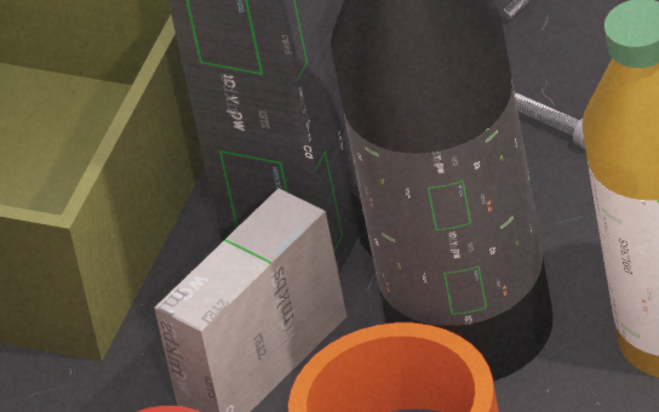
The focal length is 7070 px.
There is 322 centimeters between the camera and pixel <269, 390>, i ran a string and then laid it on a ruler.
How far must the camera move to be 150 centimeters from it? It works out to 172 centimeters.
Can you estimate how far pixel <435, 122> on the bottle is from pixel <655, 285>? It comes to 14 centimeters.
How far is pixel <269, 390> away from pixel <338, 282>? Straight line: 6 centimeters.
